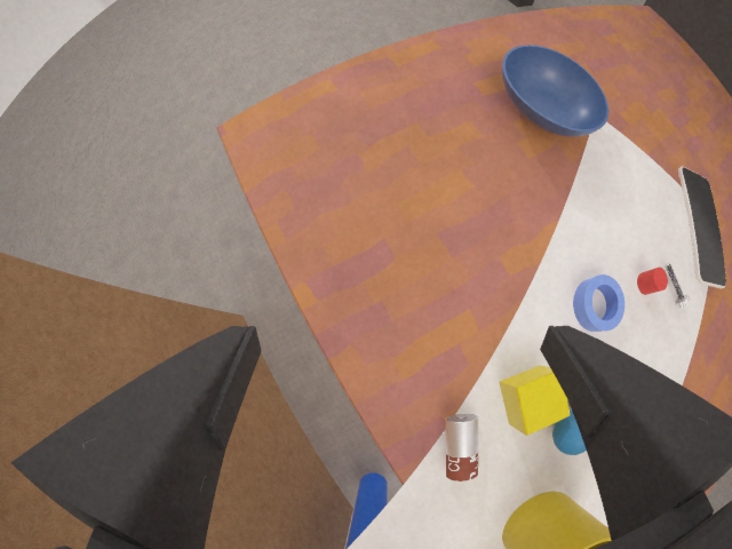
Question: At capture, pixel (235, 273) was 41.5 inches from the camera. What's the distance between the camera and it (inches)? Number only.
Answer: 41.5

